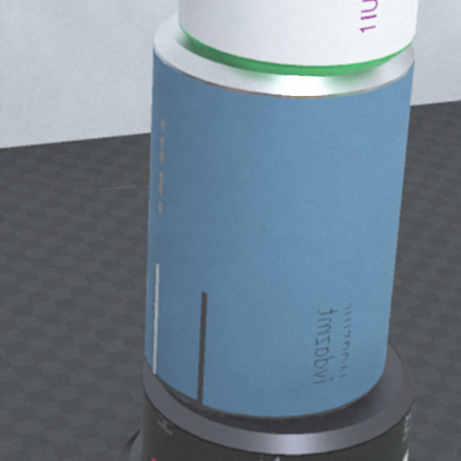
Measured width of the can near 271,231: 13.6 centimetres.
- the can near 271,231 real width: 13.6 centimetres
